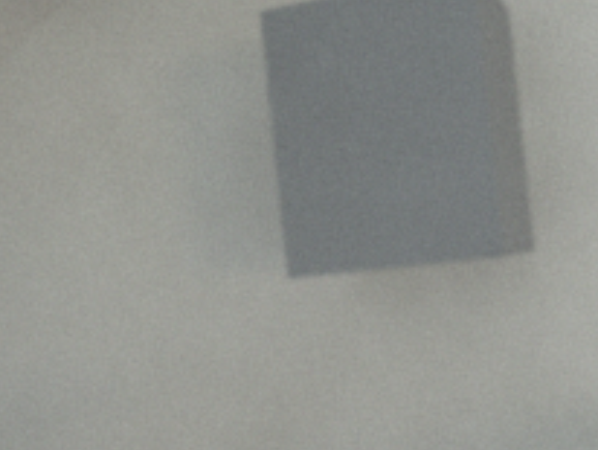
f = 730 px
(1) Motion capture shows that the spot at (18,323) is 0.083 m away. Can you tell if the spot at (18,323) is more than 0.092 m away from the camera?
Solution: No.
